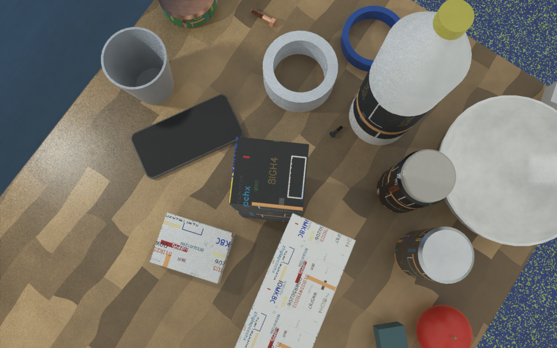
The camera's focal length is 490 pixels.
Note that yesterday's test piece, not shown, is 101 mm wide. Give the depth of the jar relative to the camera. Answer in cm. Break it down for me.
Physical size ≈ 6.4 cm
Edge pixels: (407, 155), (424, 206)
Size in the image = √((424 - 407)² + (206 - 155)²) = 54 px
Depth = focal length × physical size / size in the image = 490 × 6.4 / 54 = 58.1 cm
